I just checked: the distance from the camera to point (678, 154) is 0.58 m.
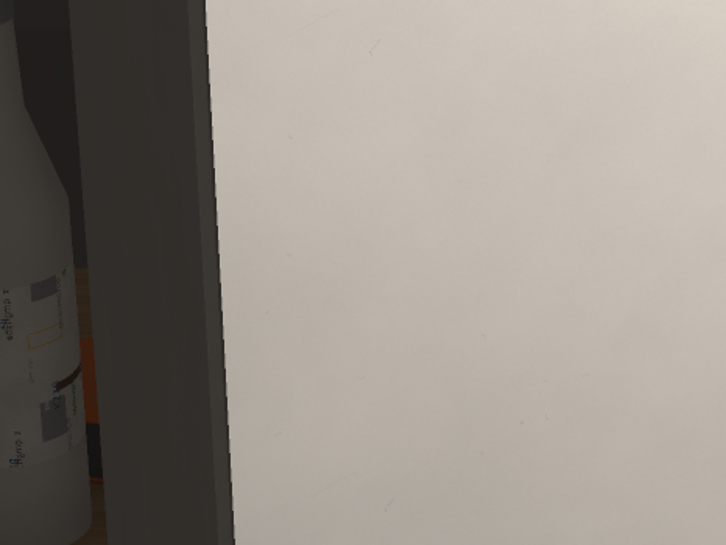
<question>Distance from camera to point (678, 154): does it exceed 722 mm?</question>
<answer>nope</answer>
